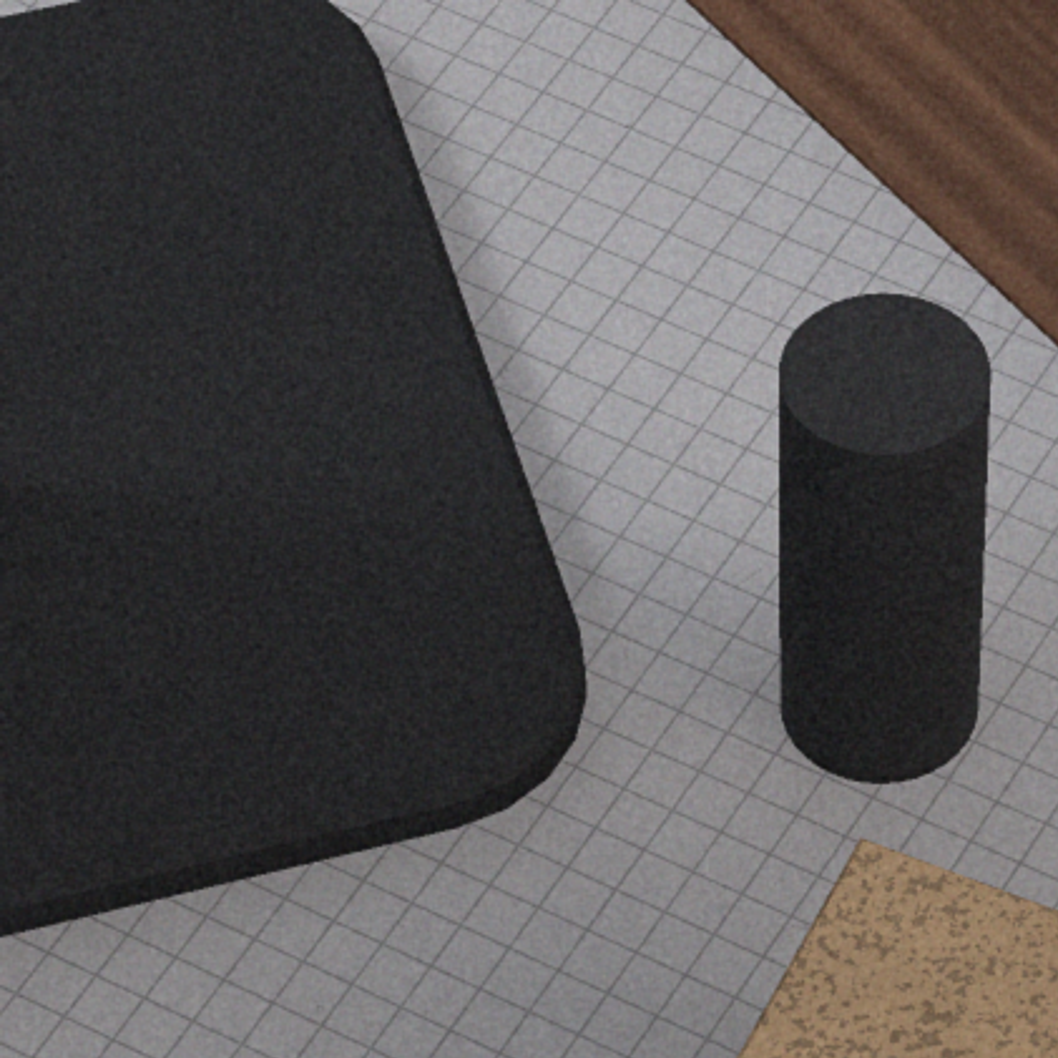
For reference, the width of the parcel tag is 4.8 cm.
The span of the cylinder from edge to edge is 2.8 cm.
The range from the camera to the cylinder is 84.1 cm.
